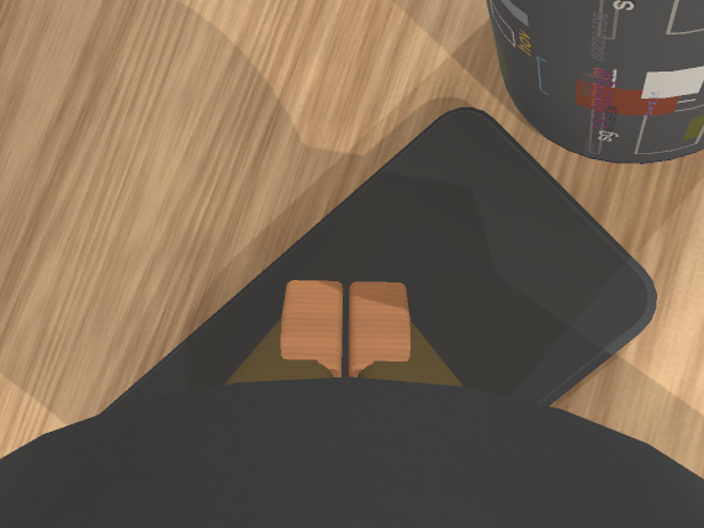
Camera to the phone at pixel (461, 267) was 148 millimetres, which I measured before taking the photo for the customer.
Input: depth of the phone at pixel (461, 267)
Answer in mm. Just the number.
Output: 148
